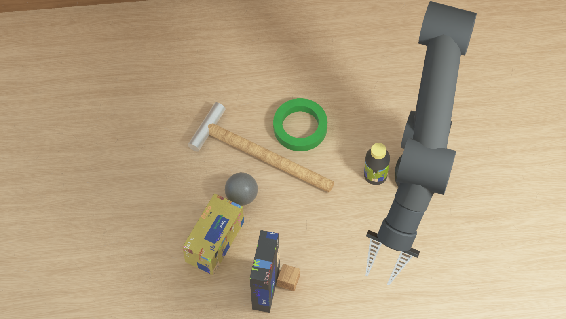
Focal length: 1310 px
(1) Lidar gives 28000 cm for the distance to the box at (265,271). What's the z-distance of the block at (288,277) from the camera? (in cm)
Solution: 254 cm or so.
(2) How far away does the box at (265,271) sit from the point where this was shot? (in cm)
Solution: 28000 cm can't be right. It looks like about 241 cm.
